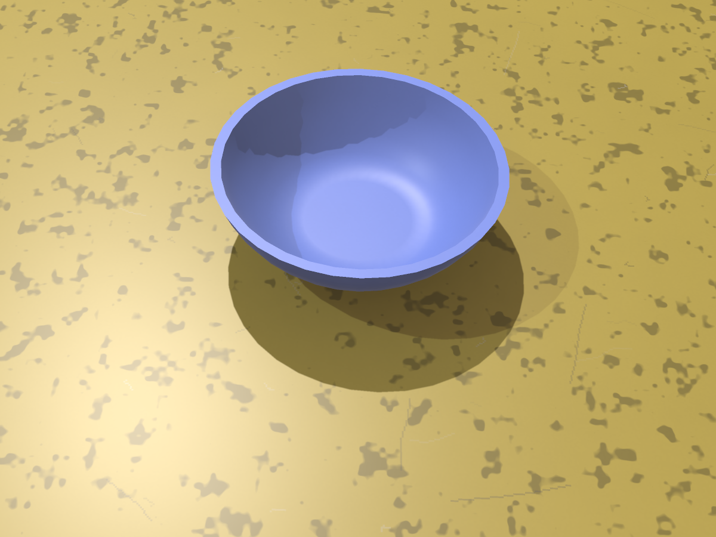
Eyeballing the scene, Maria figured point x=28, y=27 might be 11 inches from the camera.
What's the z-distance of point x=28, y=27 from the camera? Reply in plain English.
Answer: In camera coordinates, point x=28, y=27 has a depth of 15.8 inches.
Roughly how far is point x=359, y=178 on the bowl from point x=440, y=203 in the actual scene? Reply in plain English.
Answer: The direct distance between point x=359, y=178 on the bowl and point x=440, y=203 works out to 1.1 inches.
